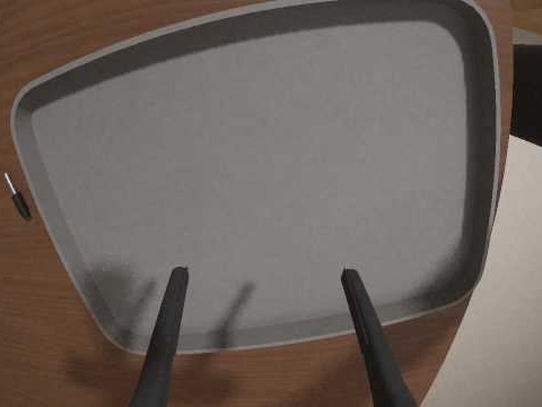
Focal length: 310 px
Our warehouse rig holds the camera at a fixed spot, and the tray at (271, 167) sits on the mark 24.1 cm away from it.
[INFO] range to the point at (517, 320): 188.2 cm
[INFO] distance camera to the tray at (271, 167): 24.1 cm
